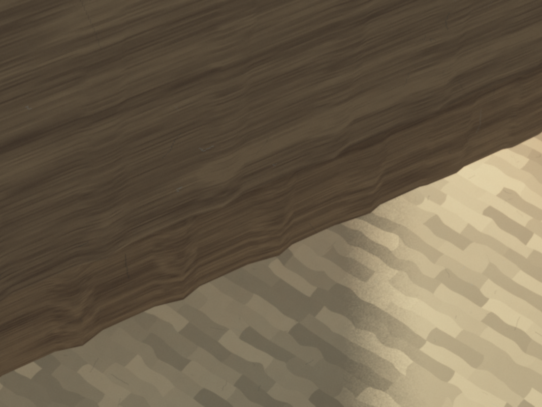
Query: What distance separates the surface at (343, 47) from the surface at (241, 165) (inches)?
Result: 2.5 in
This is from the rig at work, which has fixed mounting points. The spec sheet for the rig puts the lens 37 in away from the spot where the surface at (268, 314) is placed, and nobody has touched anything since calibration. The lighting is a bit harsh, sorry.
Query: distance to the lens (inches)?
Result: 37 in
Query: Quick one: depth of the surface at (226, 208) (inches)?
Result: 29.2 in
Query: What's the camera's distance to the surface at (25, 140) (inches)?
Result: 22.4 in
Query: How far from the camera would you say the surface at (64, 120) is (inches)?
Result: 22.5 in
